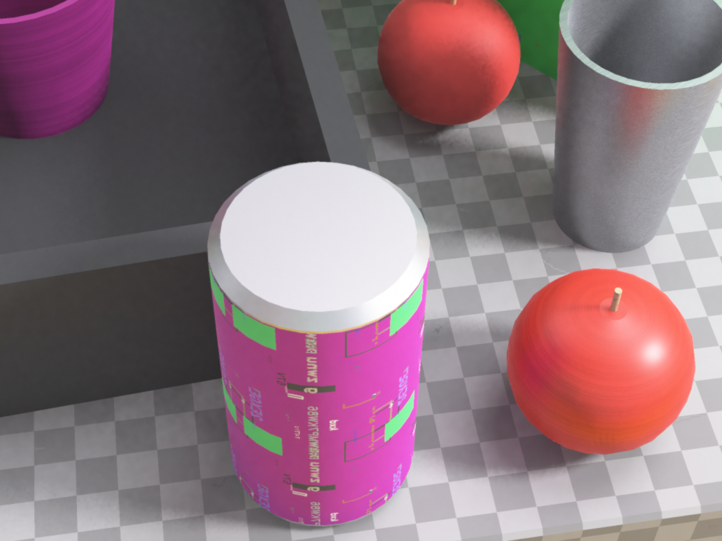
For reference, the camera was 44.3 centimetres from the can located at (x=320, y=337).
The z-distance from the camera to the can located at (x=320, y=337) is 44.3 centimetres.
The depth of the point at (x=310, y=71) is 59.1 centimetres.
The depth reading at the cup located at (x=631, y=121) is 56.2 centimetres.
